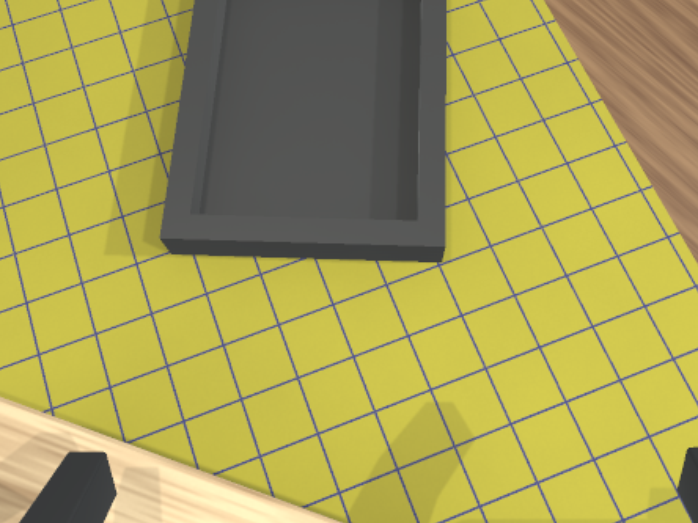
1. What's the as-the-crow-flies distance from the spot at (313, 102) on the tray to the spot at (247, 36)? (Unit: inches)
1.2
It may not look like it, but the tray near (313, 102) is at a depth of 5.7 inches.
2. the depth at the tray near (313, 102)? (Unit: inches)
5.7
